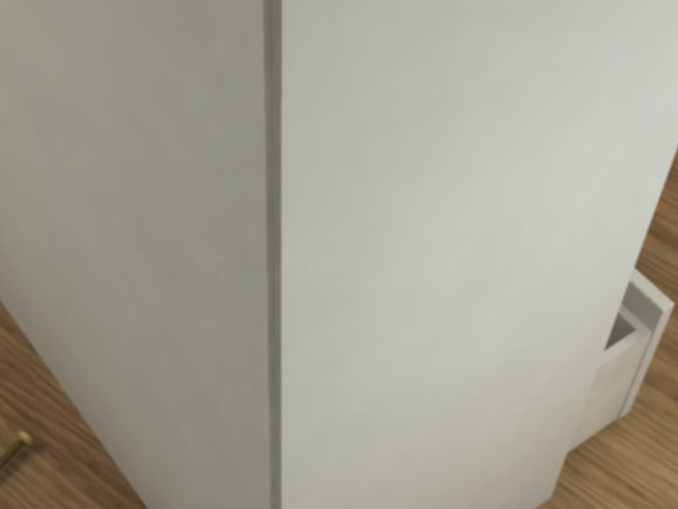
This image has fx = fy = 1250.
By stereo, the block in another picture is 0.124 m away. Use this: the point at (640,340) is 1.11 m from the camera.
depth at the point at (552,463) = 1.116 m
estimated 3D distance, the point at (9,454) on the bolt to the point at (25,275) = 0.18 m
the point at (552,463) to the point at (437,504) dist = 0.166 m
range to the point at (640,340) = 1.11 m
